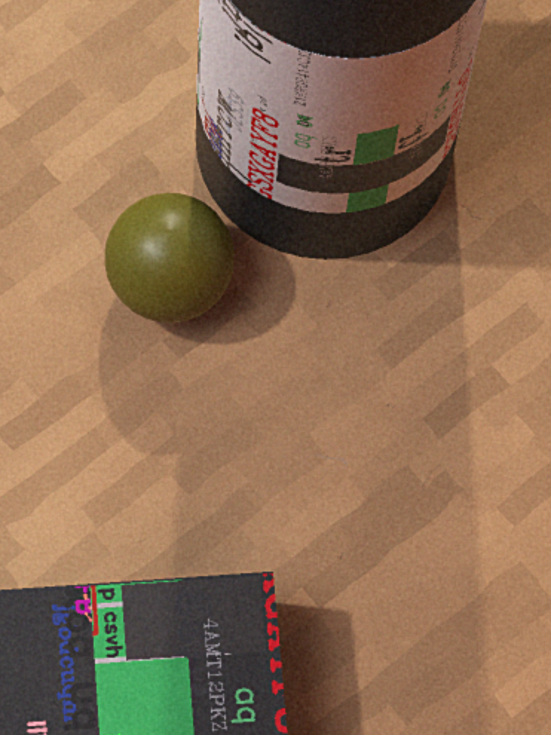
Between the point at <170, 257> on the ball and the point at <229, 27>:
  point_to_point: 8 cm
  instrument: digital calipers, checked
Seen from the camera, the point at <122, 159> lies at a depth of 83.4 cm.
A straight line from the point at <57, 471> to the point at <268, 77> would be 12.7 cm long.
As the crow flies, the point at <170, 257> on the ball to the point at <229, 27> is 8 cm.
